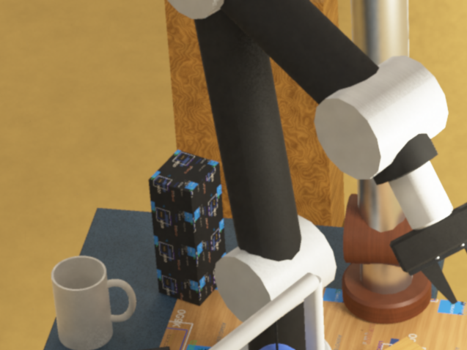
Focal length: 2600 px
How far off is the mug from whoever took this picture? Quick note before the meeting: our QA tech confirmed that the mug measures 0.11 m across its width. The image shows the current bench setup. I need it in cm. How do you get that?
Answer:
Physical size = 11.0 cm (given)
Opposite edges: (55, 306), (135, 296)
Size in the image = sqrt((135 - 55)^2 + (306 - 296)^2) = 81 px
Distance from the camera = focal length * physical size / size in the image = 2600 * 11.0 / 81 = 353.1 cm
